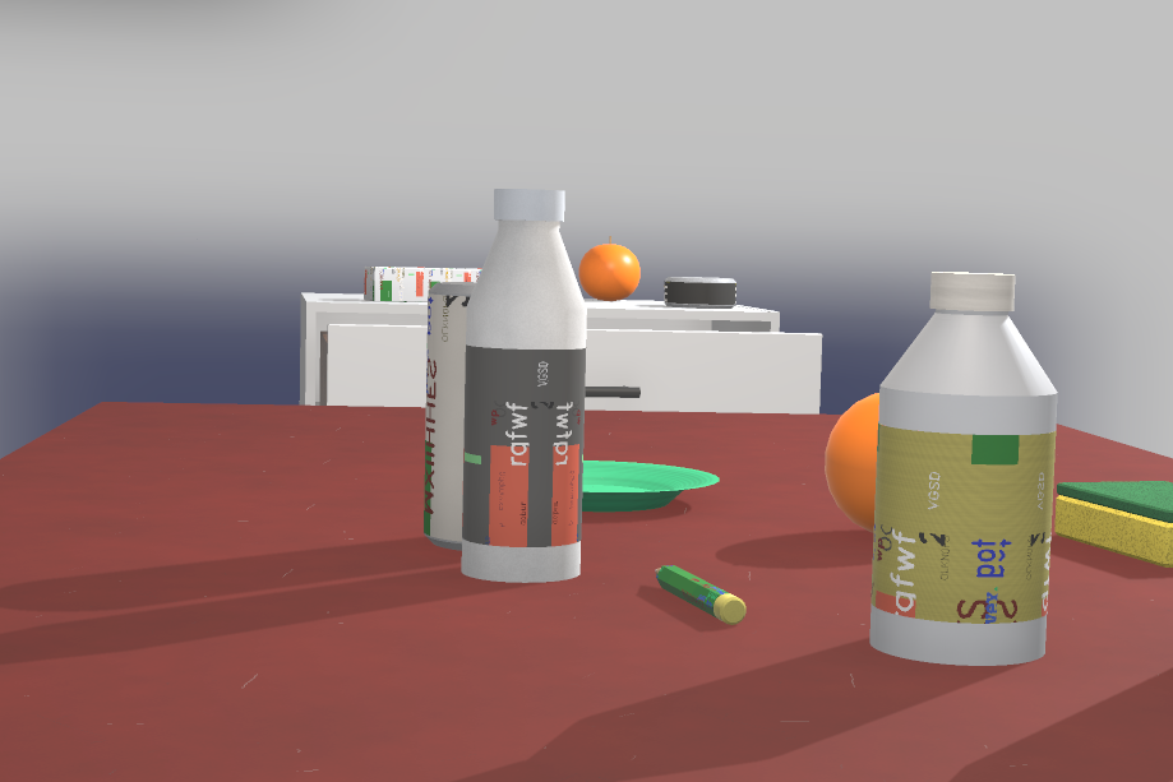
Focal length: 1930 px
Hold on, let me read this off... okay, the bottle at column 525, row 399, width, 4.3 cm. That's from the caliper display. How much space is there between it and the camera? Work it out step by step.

Physical size ≈ 4.3 cm (as stated)
Endpoints: (464, 384), (583, 387)
Apparent size = √((583 − 464)² + (387 − 384)²) = 119 px
Distance from the camera = focal length × physical size / apparent size = 1930 × 4.3 / 119 = 69.7 cm
